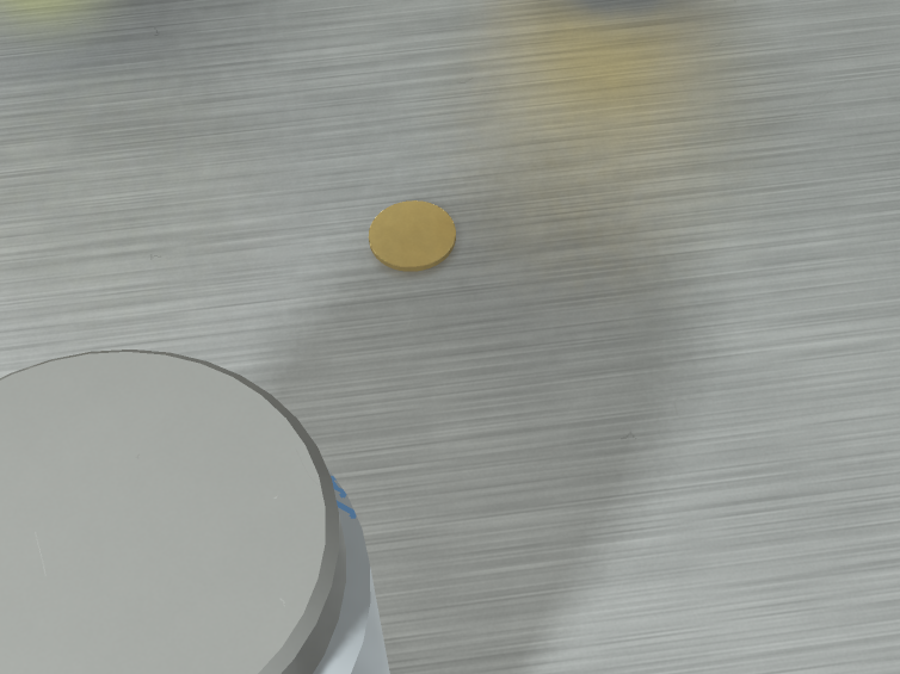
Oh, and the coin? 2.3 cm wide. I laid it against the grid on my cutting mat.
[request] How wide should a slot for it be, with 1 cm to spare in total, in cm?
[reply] 3.3
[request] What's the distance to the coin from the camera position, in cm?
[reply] 49.9
